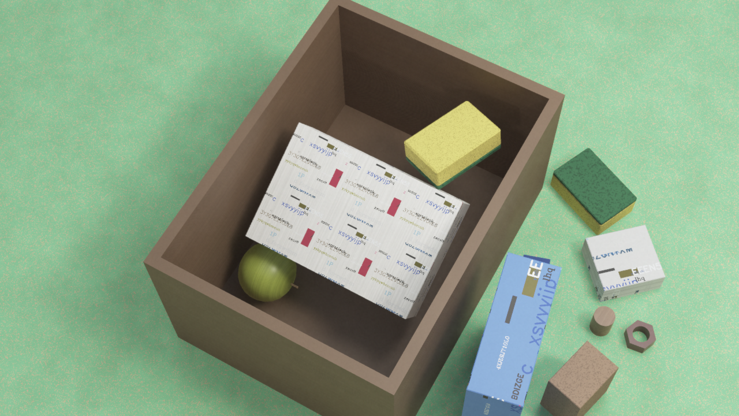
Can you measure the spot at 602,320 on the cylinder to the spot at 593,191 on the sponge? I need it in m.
0.17
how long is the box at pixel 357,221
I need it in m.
0.22
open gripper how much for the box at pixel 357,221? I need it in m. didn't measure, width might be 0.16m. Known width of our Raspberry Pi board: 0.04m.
0.15
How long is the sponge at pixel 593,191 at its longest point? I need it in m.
0.1
